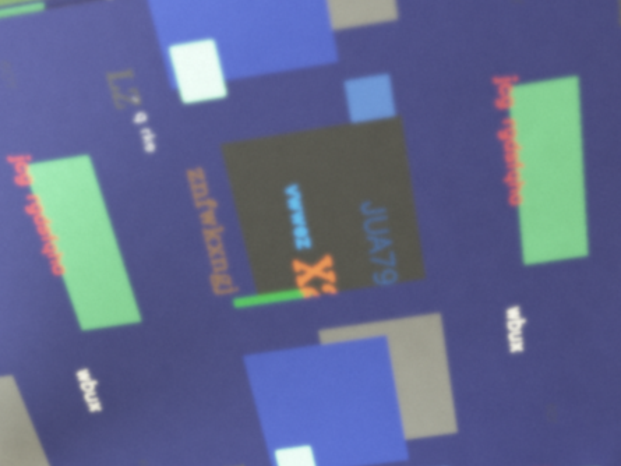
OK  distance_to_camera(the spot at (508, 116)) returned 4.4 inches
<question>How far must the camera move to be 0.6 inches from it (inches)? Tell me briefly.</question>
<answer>Going by the figure you gave, it's 3.8 inches.</answer>
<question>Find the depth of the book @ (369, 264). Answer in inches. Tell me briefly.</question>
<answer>In camera coordinates, the book @ (369, 264) has a depth of 4.8 inches.</answer>
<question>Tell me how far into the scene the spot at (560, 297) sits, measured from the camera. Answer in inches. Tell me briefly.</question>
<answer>The spot at (560, 297) sits 4.8 inches from the camera.</answer>
